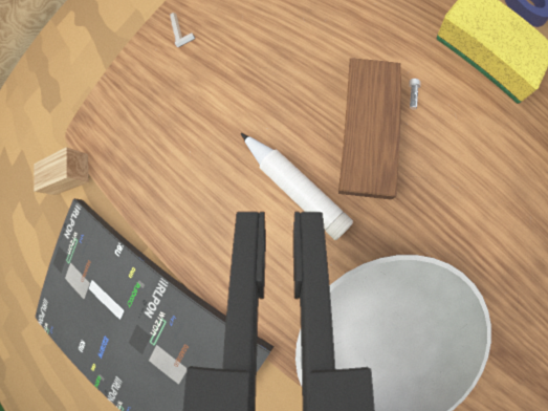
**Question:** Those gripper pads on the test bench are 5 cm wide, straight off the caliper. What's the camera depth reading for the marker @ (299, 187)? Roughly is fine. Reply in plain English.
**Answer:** Looks like 21 cm.

